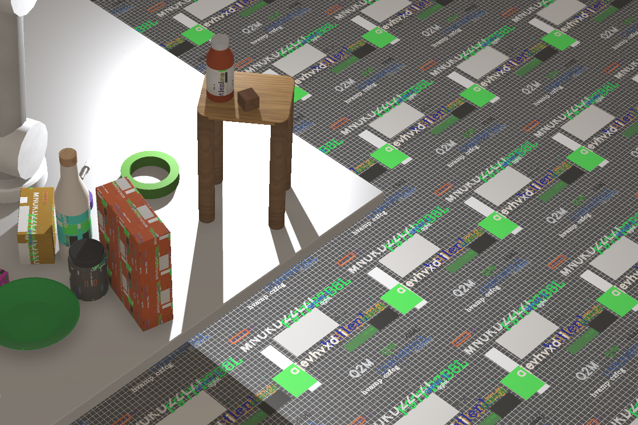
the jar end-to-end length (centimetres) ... 11
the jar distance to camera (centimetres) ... 265
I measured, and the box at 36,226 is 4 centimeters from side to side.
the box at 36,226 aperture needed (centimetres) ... 4
